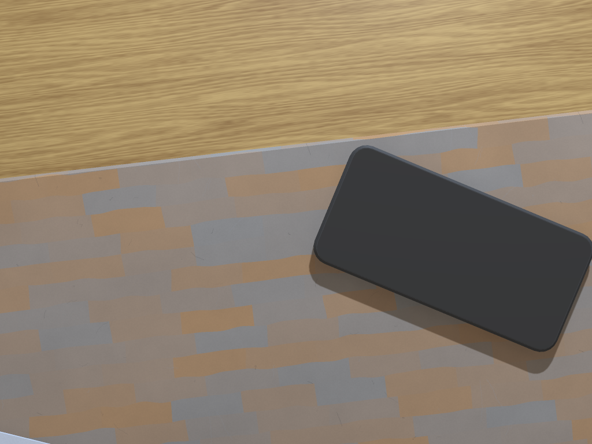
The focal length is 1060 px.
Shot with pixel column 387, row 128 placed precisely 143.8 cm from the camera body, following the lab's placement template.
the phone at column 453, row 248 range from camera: 62 cm.
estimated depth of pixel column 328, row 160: 62.7 cm.
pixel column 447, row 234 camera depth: 62 cm.
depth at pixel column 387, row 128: 143.8 cm.
